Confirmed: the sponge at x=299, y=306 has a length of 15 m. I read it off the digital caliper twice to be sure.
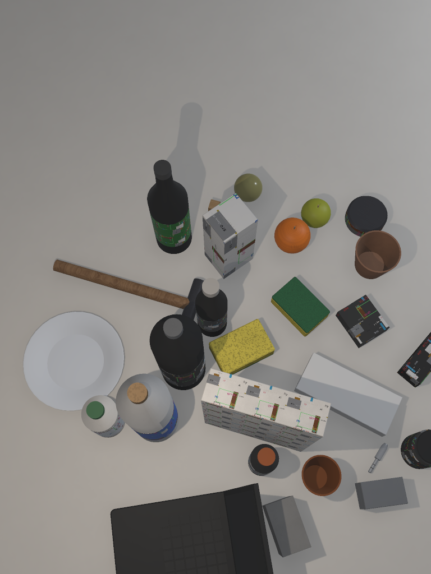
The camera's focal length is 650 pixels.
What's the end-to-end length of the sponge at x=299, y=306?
About 0.104 m, going by the photo. Is 15 m a typo?
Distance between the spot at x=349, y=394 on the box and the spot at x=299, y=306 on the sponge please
About 0.198 m.
